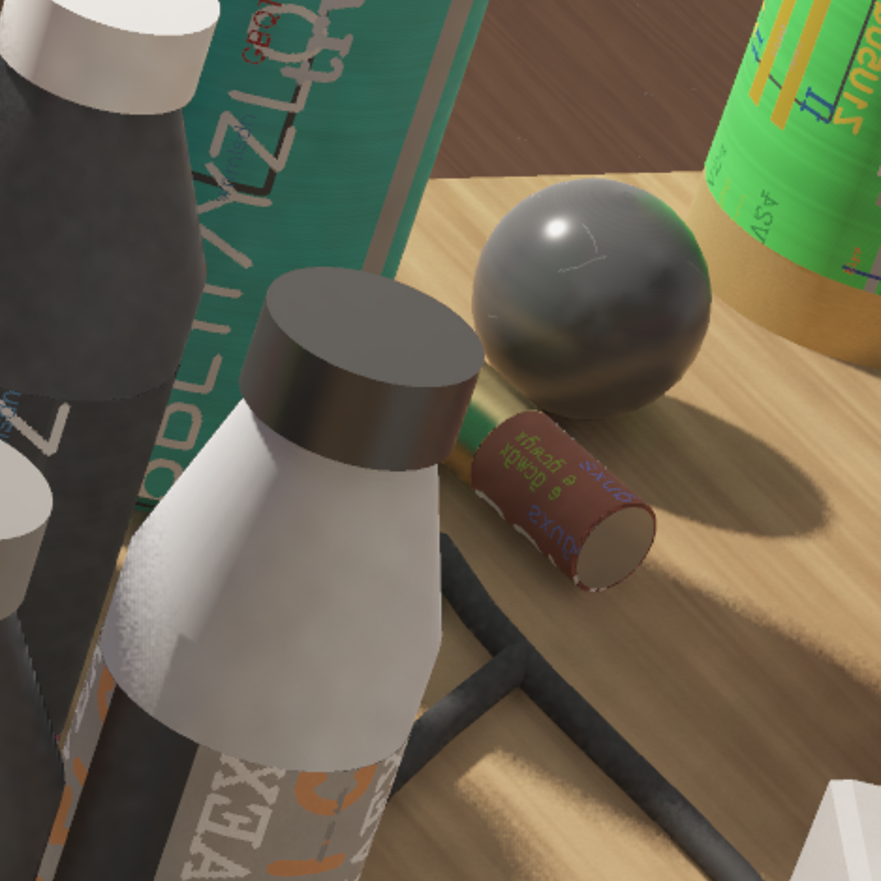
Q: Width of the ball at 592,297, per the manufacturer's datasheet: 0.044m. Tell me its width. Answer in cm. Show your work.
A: Physical size ≈ 4.4 cm (as stated)
No estimate is needed, so the answer is 4.4 cm.
